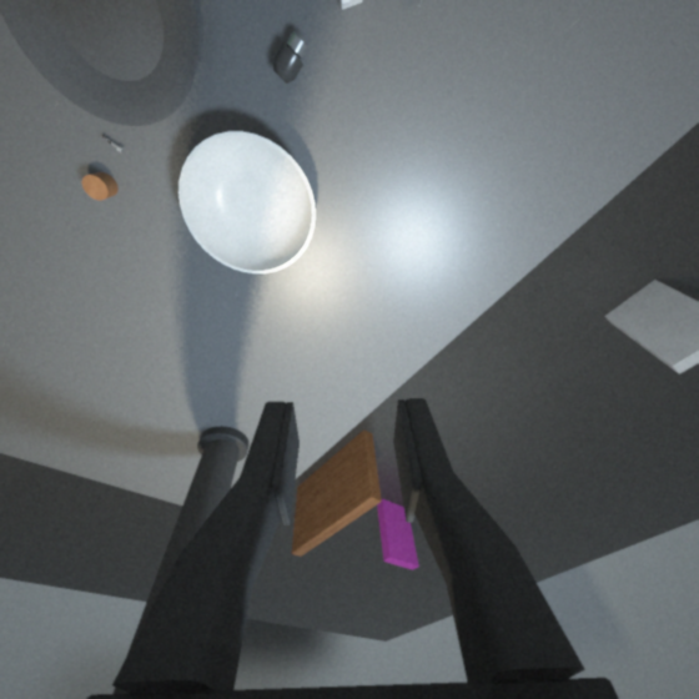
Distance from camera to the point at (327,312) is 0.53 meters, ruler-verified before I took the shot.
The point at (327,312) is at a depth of 0.53 meters.
